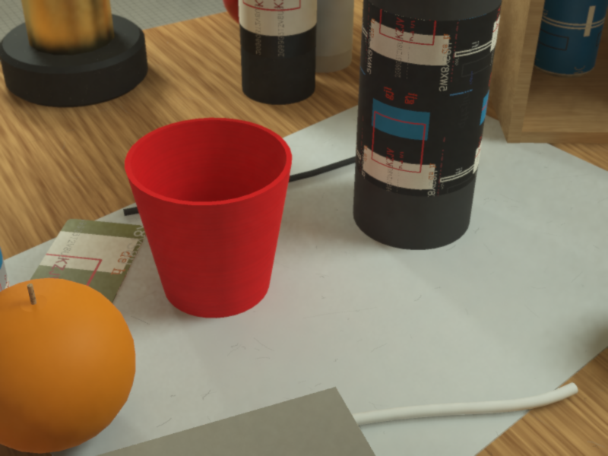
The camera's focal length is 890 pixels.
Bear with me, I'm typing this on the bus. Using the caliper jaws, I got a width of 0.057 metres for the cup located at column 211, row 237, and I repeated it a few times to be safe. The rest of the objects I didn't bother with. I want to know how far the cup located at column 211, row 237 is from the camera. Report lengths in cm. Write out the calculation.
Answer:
Real span = 5.7 cm (your figure)
Opposite edges: (146, 237), (285, 192)
Span in pixels = √((285 - 146)² + (237 - 192)²) = 146 px
Distance = focal length × real span / span in pixels = 890 × 5.7 / 146 = 34.7 cm
